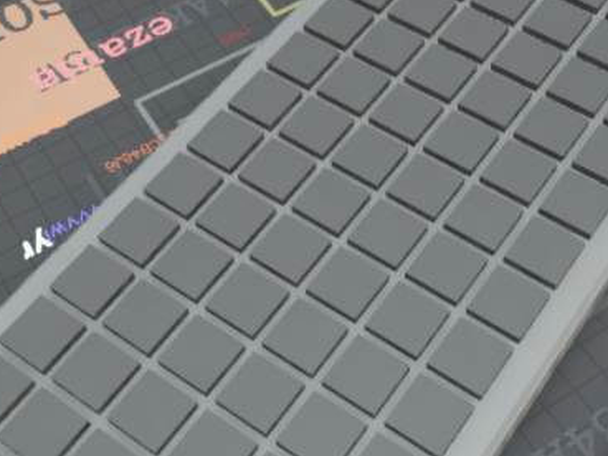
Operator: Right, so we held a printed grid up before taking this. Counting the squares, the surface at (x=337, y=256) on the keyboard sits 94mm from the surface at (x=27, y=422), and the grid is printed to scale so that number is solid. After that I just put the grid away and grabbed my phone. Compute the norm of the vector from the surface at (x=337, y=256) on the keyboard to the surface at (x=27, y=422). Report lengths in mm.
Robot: 94
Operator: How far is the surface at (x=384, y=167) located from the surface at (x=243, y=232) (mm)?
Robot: 47
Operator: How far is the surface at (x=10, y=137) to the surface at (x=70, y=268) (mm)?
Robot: 72
